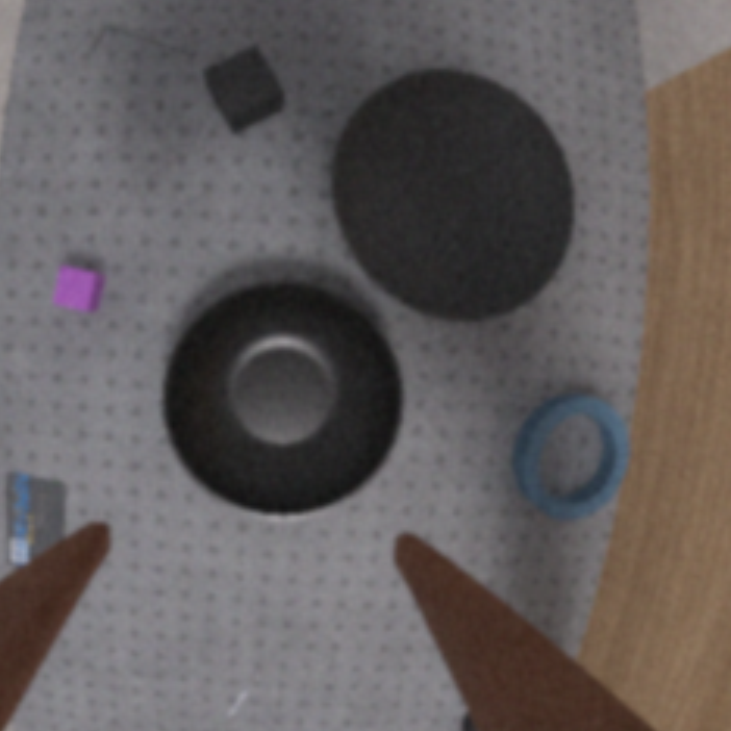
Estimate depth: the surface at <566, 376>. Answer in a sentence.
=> I'd estimate 47.7 cm.
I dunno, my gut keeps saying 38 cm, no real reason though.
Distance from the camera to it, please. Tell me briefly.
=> Depth: 47.7 cm.
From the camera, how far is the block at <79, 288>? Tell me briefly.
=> Depth: 37.9 cm.
